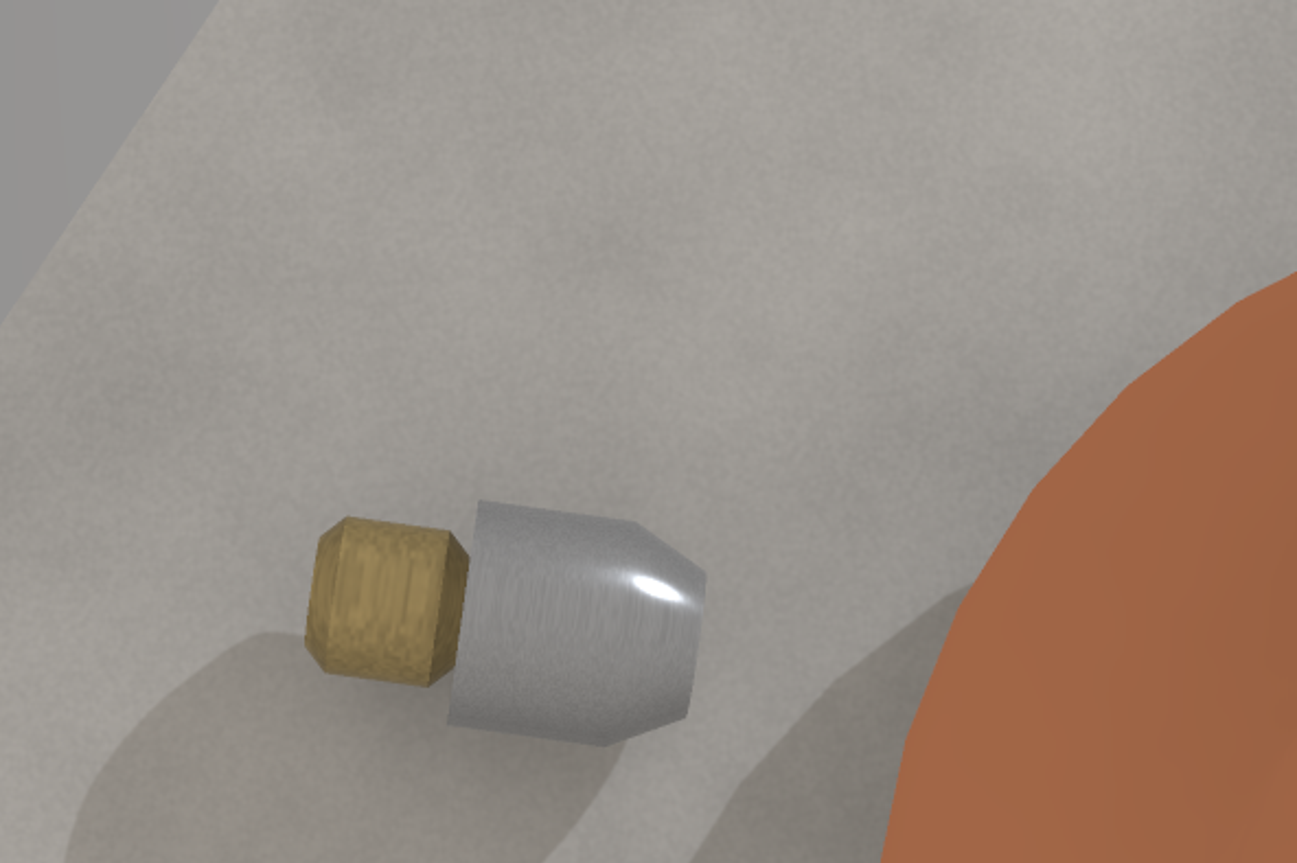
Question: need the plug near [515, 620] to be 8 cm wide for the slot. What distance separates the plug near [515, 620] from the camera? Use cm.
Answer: About 47.5 cm

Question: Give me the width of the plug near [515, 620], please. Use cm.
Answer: About 2.1 cm

